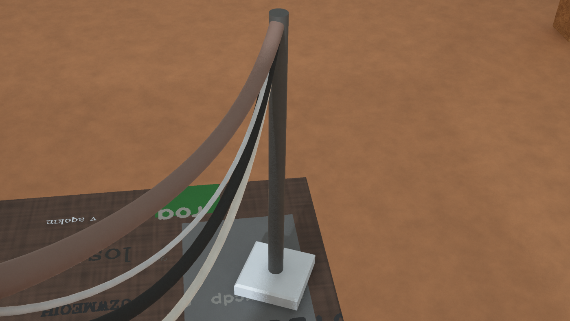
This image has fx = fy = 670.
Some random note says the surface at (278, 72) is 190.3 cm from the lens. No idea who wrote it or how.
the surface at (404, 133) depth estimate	187.3 cm
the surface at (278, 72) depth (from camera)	47 cm
